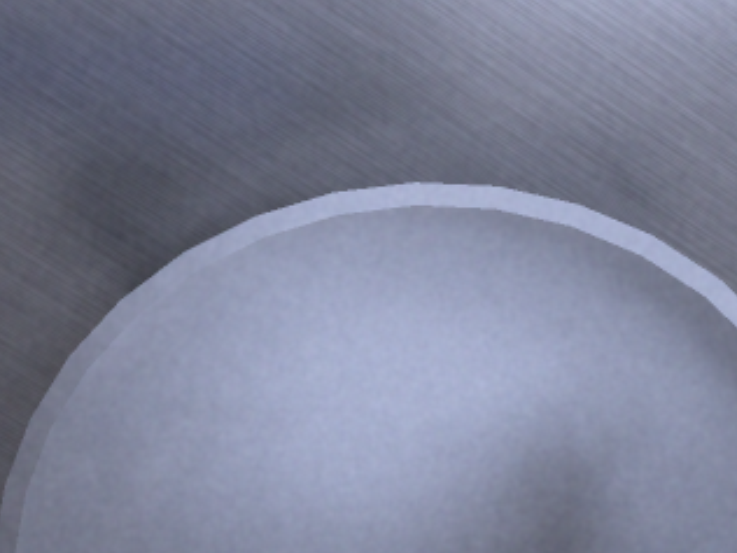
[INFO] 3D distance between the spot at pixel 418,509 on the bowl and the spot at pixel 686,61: 83 millimetres.
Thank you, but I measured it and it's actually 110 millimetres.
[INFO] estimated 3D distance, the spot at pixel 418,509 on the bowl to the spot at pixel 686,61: 110 millimetres.
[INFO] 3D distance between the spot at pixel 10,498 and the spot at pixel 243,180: 77 millimetres.
